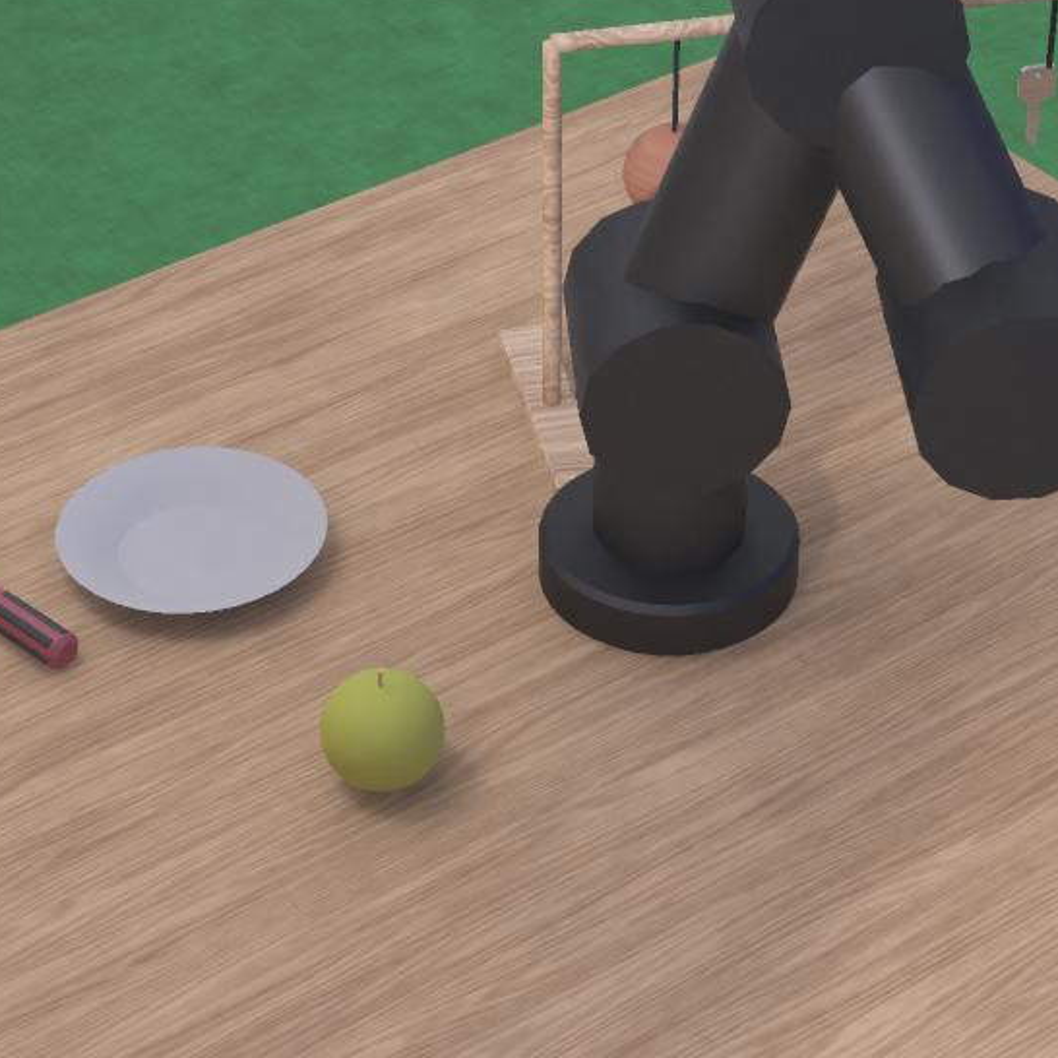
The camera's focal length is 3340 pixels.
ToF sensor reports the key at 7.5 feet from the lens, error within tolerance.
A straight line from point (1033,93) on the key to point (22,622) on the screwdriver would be 2.5 feet long.
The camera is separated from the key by 7.5 feet.
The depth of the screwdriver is 6.9 feet.
